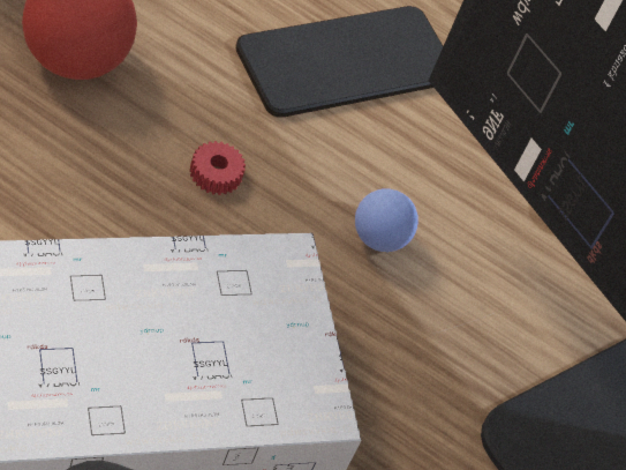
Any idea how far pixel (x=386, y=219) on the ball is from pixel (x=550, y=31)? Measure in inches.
7.3 inches

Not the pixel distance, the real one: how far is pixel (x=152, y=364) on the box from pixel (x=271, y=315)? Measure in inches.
3.3 inches

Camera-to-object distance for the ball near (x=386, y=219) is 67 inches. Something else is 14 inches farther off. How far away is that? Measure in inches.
81 inches

